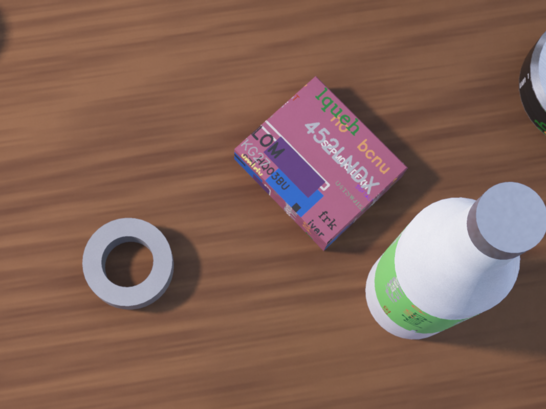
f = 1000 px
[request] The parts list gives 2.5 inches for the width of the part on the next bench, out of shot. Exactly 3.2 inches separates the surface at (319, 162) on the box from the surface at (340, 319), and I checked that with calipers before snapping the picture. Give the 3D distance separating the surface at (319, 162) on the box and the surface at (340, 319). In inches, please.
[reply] 3.2 inches.
